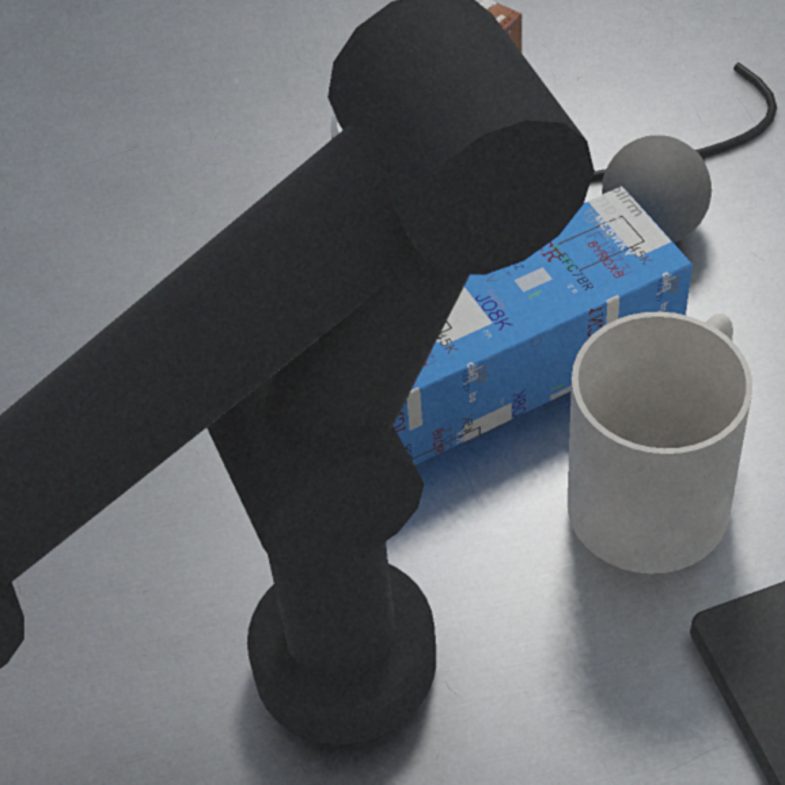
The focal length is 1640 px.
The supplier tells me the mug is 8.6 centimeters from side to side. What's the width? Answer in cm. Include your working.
Physical size ≈ 8.6 cm (as stated)
There's nothing to calculate: the width is 8.6 cm.
